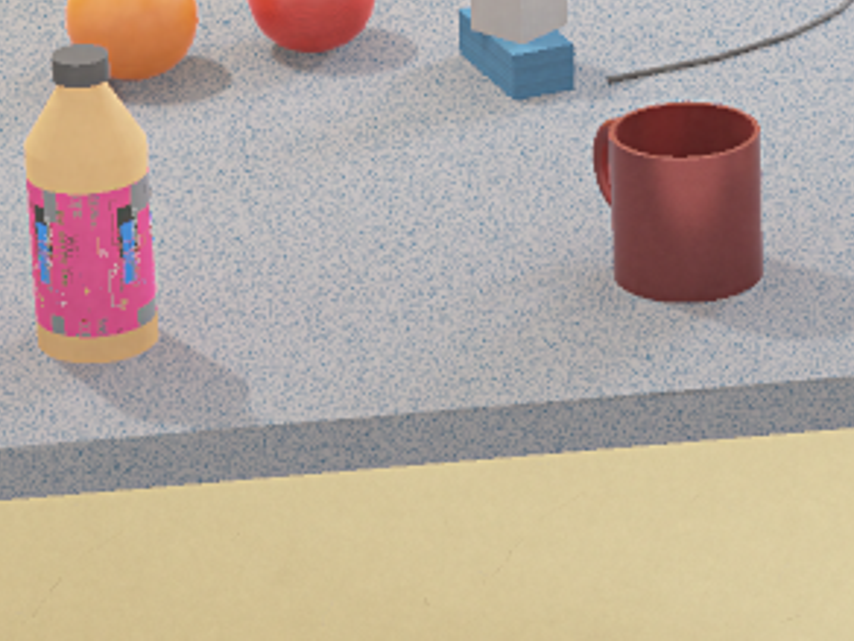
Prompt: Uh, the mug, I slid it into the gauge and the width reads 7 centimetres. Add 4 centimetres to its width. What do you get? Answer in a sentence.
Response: Going by the figure you gave, it's 11 centimetres.

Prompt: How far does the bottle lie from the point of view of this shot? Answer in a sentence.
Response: That's 270 centimetres.

